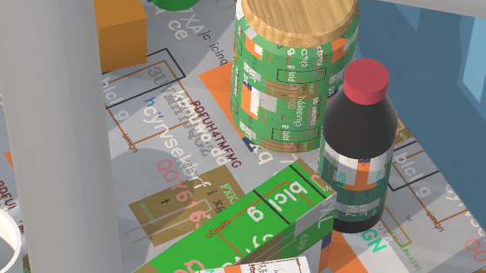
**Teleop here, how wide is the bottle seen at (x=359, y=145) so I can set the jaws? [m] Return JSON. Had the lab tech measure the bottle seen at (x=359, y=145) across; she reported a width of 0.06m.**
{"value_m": 0.06}

